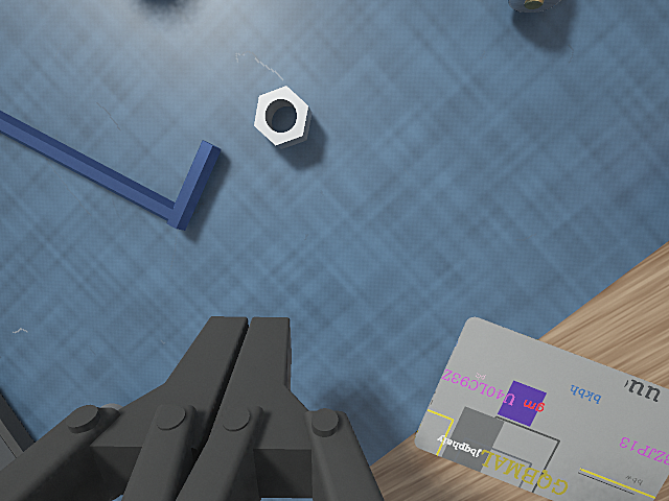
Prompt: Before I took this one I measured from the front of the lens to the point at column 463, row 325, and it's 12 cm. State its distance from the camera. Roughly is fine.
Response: 12 cm

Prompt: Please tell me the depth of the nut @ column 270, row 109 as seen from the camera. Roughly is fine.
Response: 11 cm

